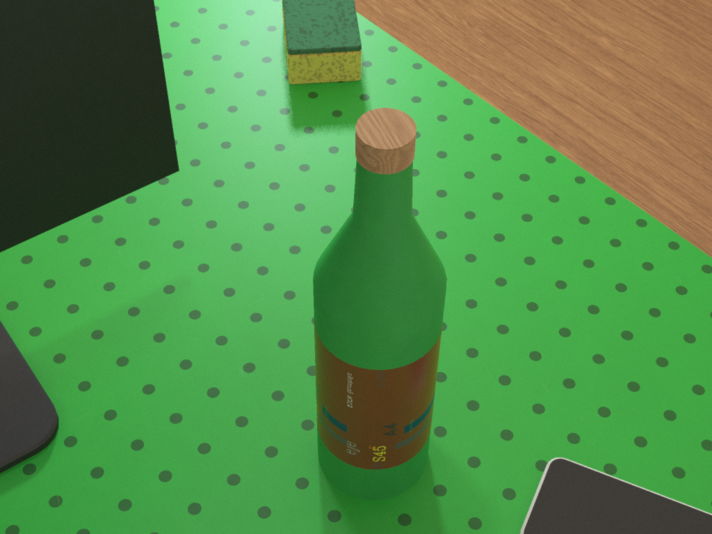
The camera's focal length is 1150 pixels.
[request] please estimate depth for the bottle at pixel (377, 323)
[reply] 24.6 inches.
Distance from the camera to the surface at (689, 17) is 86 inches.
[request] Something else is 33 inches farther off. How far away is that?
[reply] 119 inches.
